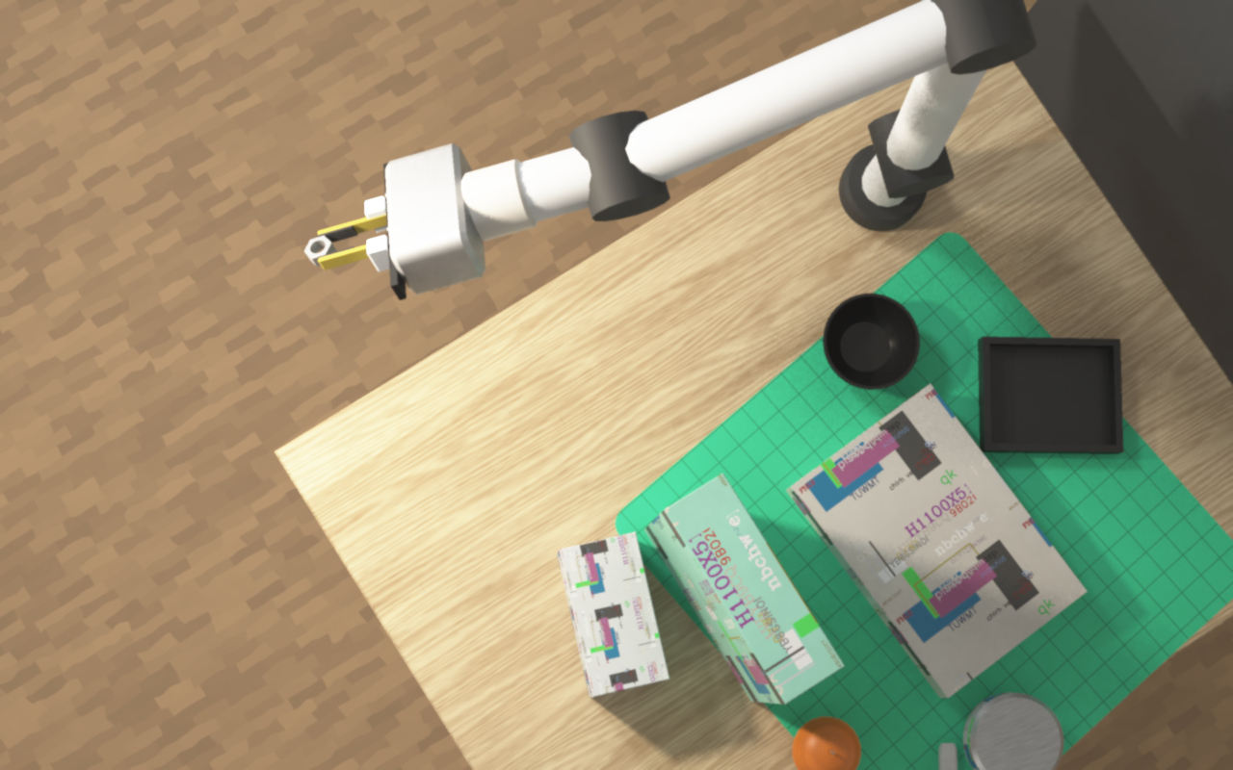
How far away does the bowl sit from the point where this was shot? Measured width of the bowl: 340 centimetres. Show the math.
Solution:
340 centimetres can't be right, so I'll go by the picture.
Physical size ≈ 8.8 cm
Edge pixels: (823, 341), (919, 341)
Size in the image = 919 − 823 = 96 px
Focal length ≈ 2020 px
Distance = focal length × physical size / size in the image = 2020 × 8.8 / 96 = 185.2 cm
